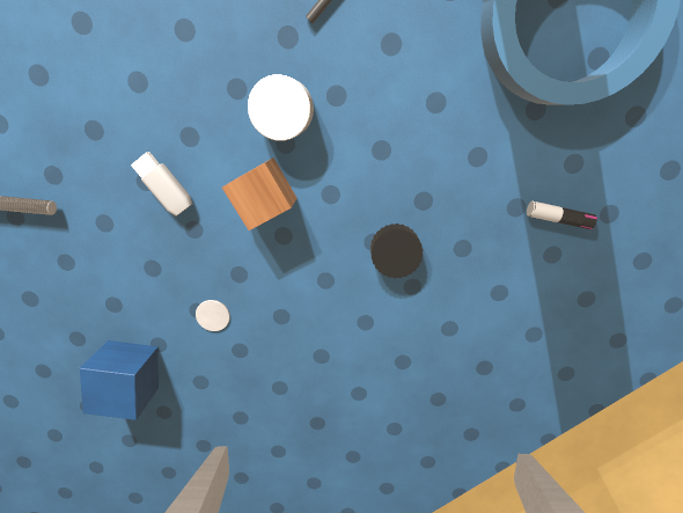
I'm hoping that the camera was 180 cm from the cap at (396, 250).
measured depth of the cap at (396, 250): 29.7 cm
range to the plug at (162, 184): 29 cm
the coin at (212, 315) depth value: 33 cm
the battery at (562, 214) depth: 29 cm
